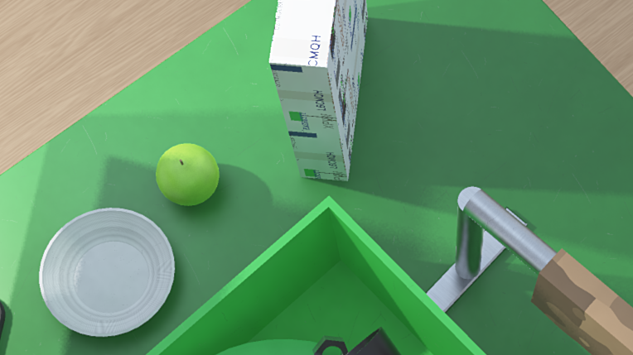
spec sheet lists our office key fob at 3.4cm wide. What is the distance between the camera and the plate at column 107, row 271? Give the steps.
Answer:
True span ≈ 14.0 cm
Edges: (46, 302), (167, 241)
Span in the image = √((167 − 46)² + (302 − 241)²) = 136 px
Focal length ≈ 1320 px
Distance = focal length × true span ÷ span in the image = 1320 × 14.0 ÷ 136 = 135.9 cm
